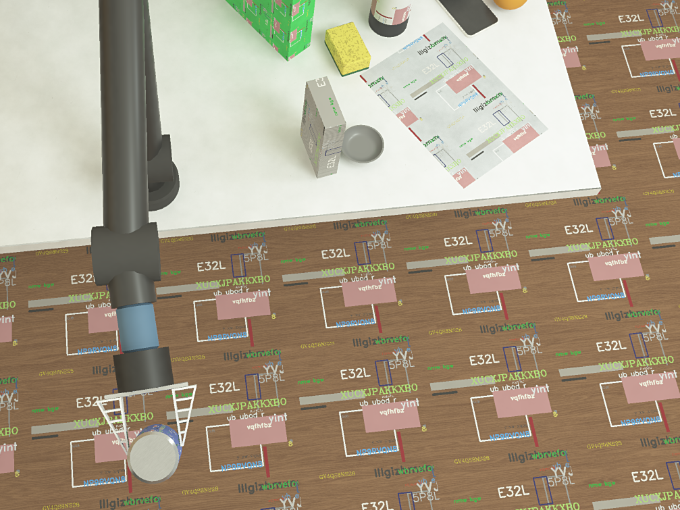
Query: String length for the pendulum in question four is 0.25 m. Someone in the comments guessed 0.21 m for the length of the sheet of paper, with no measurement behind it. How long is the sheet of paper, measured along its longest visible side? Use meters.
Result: about 0.29 m
